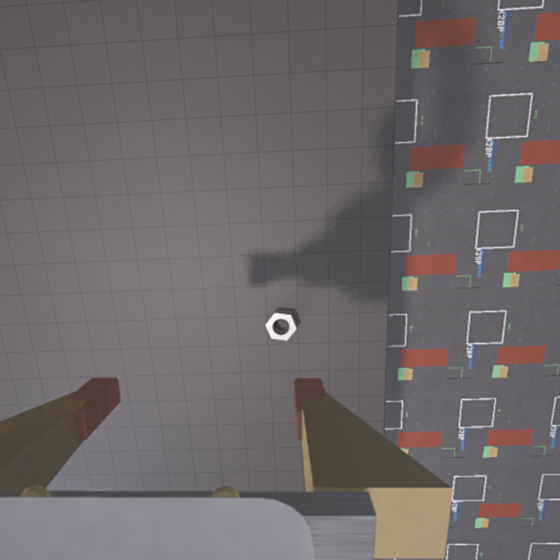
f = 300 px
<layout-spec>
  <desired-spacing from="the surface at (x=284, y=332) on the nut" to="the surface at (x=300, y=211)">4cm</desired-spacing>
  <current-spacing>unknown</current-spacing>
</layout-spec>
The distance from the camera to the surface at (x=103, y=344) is 23.3cm.
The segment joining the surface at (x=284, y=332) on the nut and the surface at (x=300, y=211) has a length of 8.7cm.
